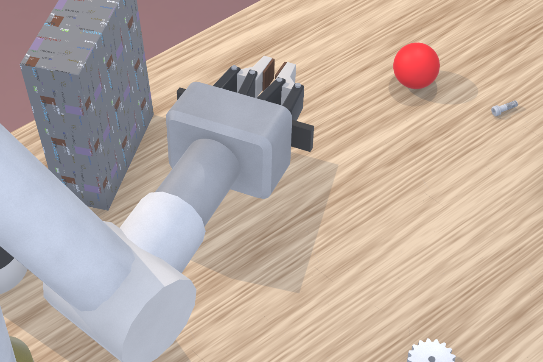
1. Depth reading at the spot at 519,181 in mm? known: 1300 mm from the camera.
1300
